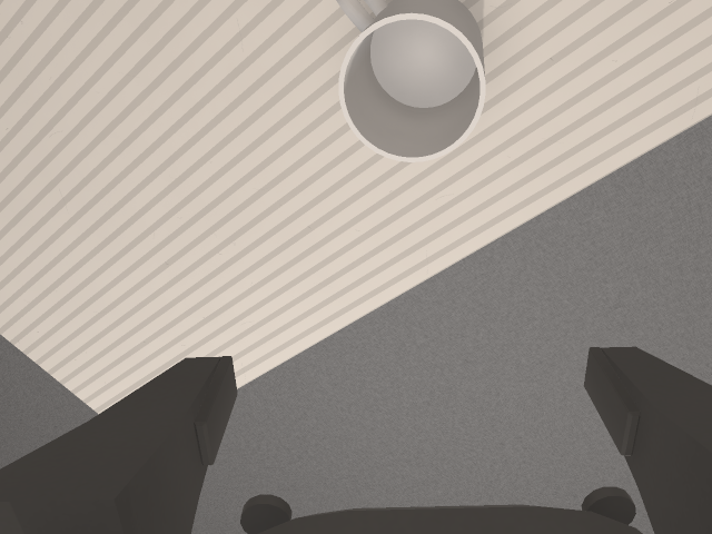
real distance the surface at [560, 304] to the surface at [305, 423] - 923 millimetres
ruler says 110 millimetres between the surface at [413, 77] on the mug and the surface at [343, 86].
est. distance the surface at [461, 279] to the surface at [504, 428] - 576 millimetres
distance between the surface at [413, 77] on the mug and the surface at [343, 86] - 110 millimetres
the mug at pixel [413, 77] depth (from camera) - 429 millimetres
